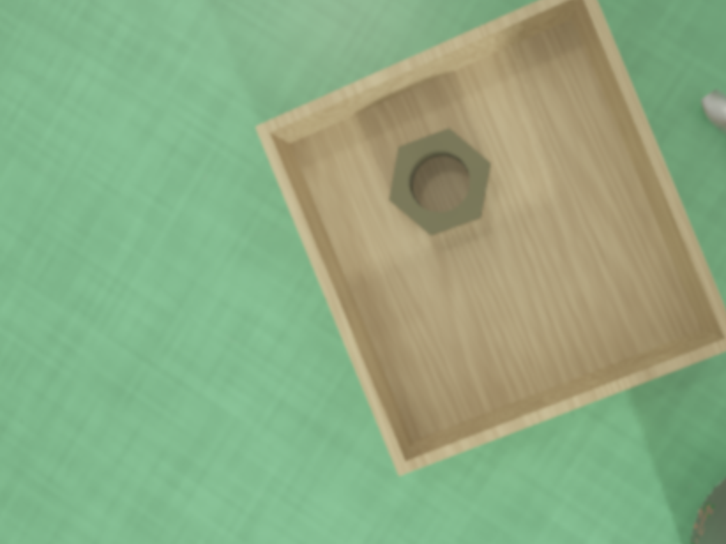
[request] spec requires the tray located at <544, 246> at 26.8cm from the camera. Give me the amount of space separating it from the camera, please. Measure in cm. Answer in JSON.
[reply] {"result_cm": 28.9}
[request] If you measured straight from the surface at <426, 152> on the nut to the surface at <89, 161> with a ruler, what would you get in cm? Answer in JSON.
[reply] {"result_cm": 13.2}
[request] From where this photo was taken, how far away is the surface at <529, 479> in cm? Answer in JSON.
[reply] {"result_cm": 29.6}
